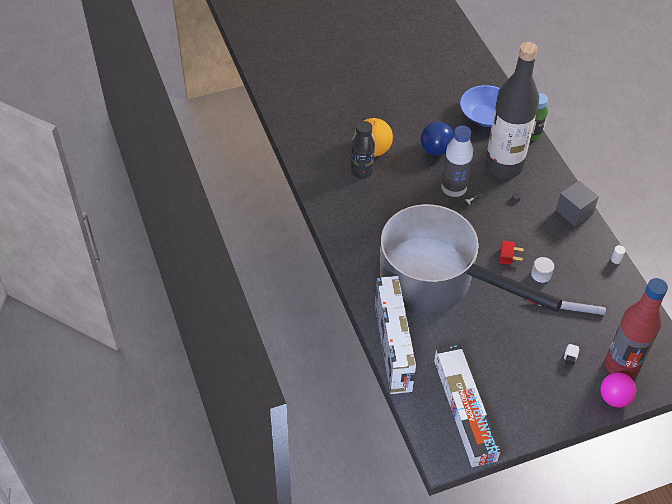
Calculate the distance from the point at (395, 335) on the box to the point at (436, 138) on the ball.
about 0.5 m

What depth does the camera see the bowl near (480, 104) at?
about 2.1 m

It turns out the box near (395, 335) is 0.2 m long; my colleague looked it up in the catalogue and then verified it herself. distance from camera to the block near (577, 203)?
about 1.9 m

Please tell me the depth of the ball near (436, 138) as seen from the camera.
about 2 m

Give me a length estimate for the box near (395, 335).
0.2 m

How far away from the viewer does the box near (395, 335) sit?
about 1.7 m

